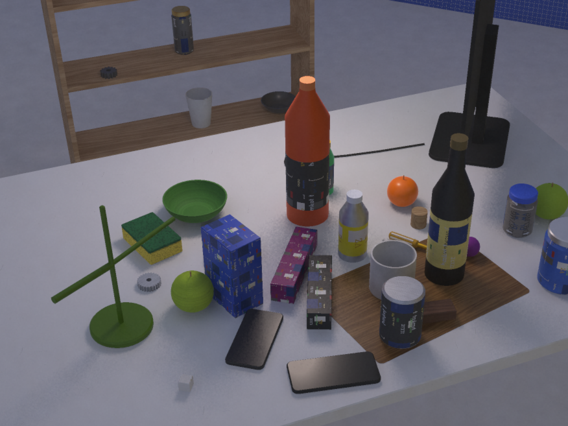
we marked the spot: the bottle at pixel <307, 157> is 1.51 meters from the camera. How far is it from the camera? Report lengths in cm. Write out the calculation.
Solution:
Distance = 151.0 cm (as stated)
Answer: 151.0 cm
